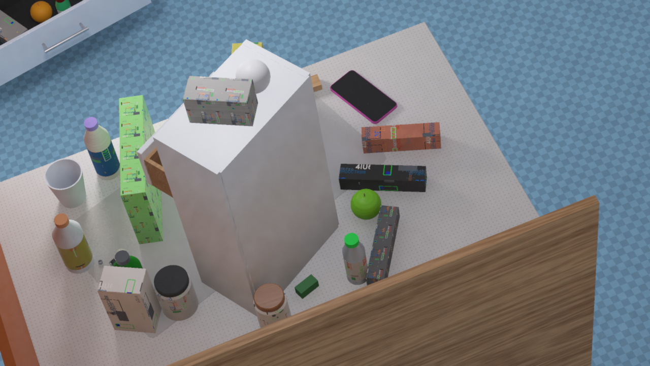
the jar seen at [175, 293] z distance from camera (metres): 3.25
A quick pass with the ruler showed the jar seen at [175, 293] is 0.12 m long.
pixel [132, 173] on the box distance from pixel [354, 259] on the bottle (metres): 0.49
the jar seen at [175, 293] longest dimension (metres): 0.12
